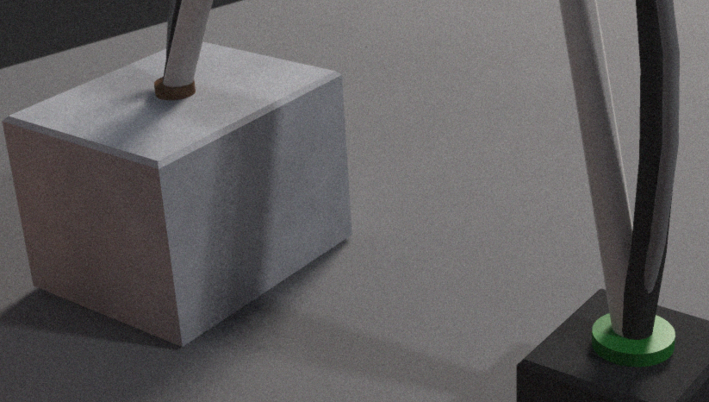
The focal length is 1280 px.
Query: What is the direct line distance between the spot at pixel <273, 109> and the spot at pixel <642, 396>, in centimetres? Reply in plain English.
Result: Somewhere around 19 cm.
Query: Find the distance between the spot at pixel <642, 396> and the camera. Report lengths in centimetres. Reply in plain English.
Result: Roughly 40.8 cm.
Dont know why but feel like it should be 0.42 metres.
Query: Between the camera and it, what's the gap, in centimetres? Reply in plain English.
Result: Approximately 40.8 cm.
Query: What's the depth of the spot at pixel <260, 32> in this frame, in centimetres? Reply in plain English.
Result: Looks like 84.3 cm.
